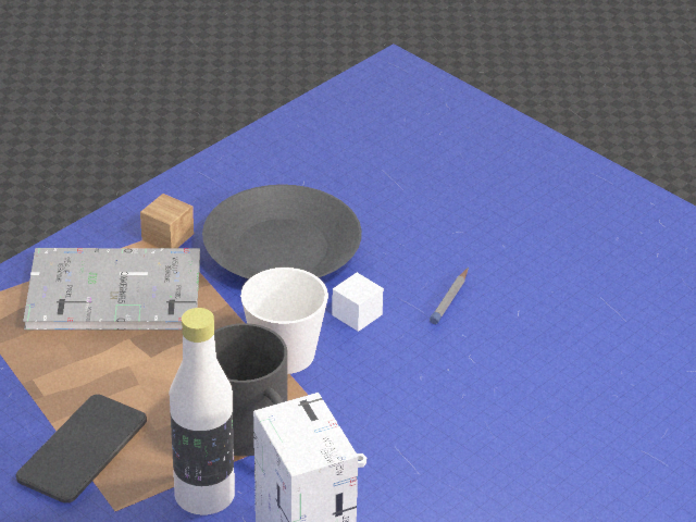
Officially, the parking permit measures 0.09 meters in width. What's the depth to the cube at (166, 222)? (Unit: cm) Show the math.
True span ≈ 6.0 cm
Opposite edges: (140, 220), (193, 220)
Span in pixels = 193 - 140 = 53 px
Focal length ≈ 2010 px
Distance from the camera = focal length × true span / span in pixels = 2010 × 6.0 / 53 = 227.5 cm
